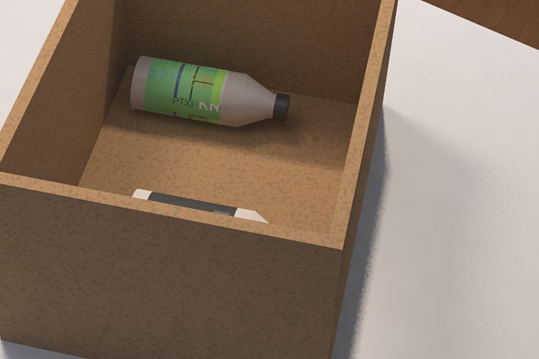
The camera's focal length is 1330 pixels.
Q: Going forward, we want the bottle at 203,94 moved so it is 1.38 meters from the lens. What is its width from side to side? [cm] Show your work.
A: Depth ≈ 140.8 cm
Edges: (205, 121), (215, 68)
Span in pixels = sqrt((215 - 205)^2 + (121 - 68)^2) = 54 px
Real span = depth * span in pixels / focal length = 140.8 * 54 / 1330 = 5.7 cm
